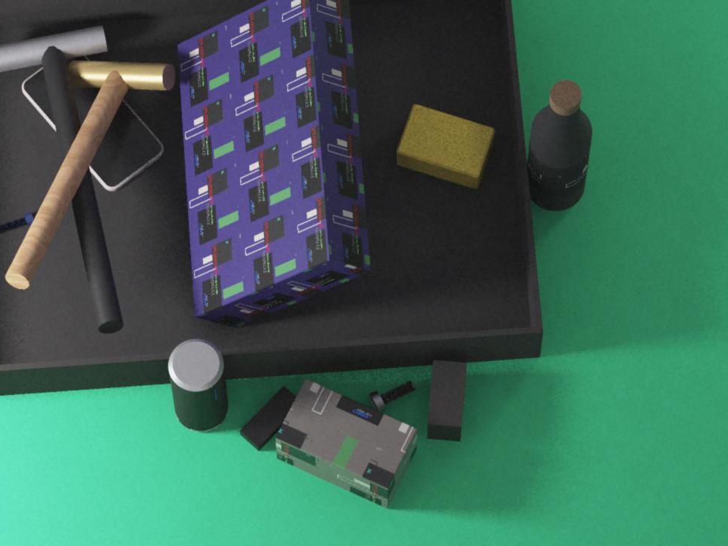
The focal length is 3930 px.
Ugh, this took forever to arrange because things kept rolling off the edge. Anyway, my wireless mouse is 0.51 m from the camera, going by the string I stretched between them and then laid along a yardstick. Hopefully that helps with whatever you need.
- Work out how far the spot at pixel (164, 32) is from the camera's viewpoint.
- approx. 4.02 m
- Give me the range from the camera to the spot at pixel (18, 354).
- approx. 3.9 m
